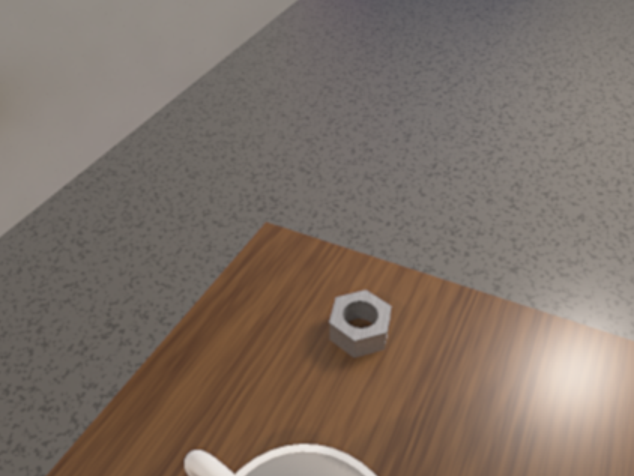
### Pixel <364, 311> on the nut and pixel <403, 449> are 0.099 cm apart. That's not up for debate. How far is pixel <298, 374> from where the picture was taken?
about 0.322 metres

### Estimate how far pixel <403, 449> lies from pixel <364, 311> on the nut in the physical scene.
Roughly 0.099 metres. The 0.099 cm figure must have the wrong number or unit.

